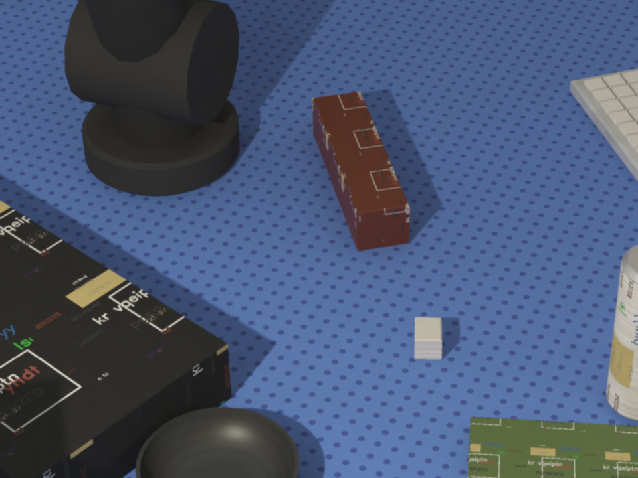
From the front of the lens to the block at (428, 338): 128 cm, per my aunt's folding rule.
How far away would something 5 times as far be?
That comes to 640 cm.
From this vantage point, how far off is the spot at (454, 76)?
160 cm from the camera.
